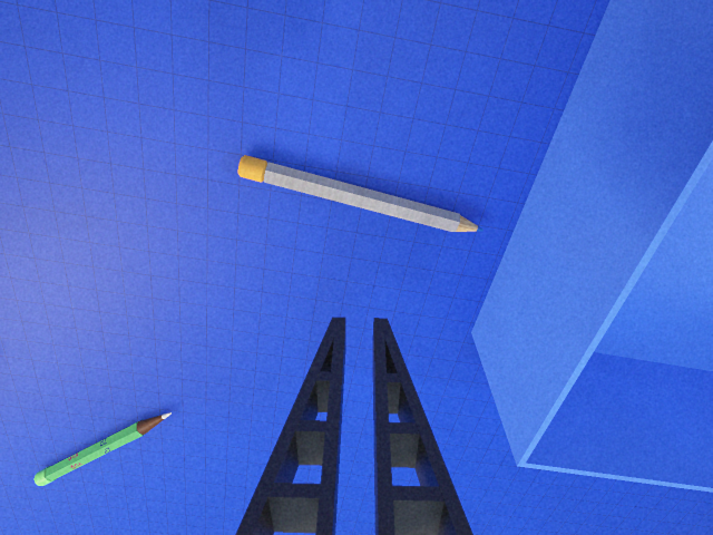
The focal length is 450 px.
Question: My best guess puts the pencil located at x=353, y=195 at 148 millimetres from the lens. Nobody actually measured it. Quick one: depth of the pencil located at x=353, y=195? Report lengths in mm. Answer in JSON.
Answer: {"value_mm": 177}

